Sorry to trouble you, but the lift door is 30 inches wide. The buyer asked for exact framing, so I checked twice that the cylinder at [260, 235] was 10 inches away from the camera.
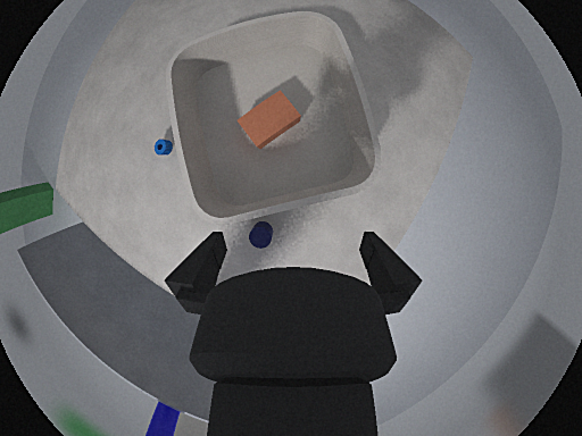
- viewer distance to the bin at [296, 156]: 10 inches
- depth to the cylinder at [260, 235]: 10 inches
